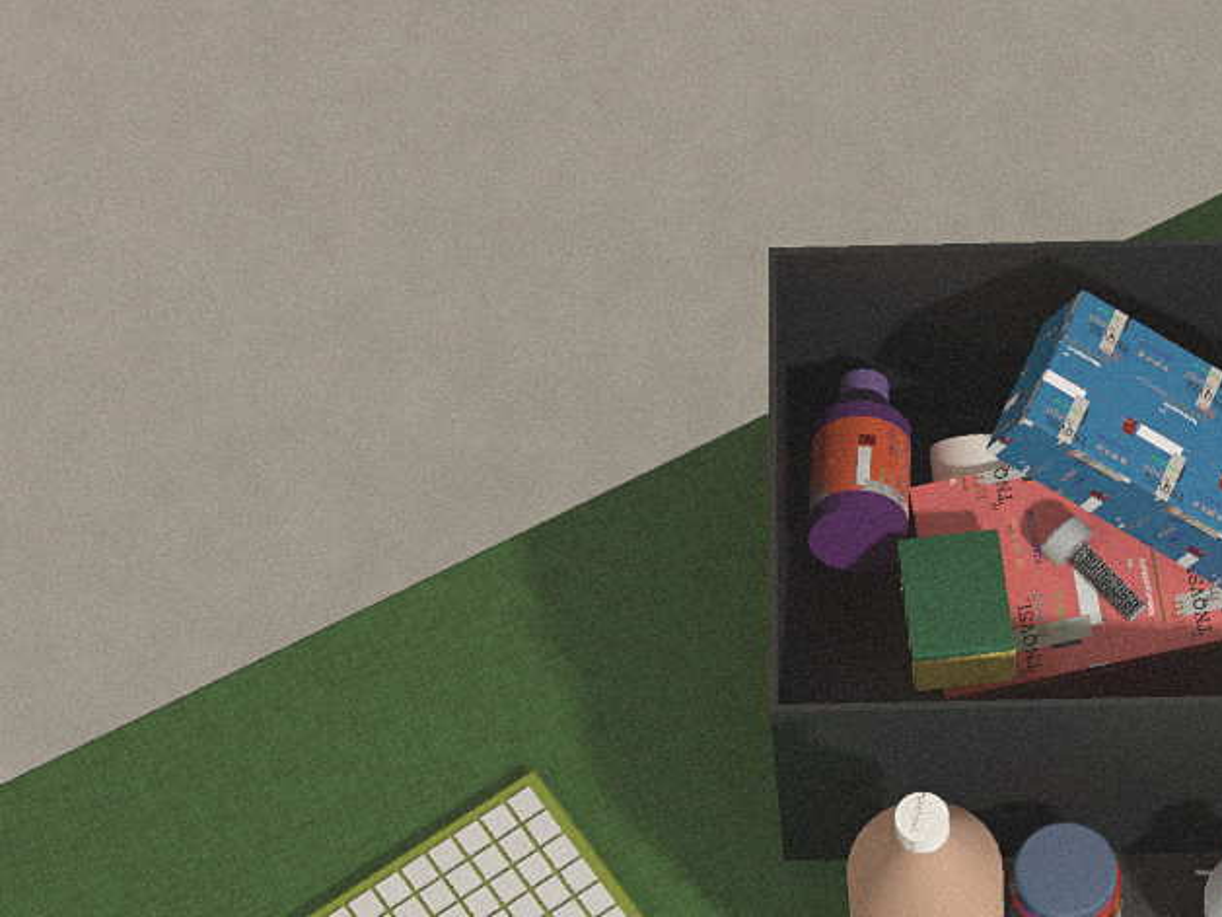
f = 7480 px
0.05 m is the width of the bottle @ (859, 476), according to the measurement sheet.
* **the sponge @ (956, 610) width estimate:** 0.05 m
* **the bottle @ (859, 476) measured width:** 0.05 m
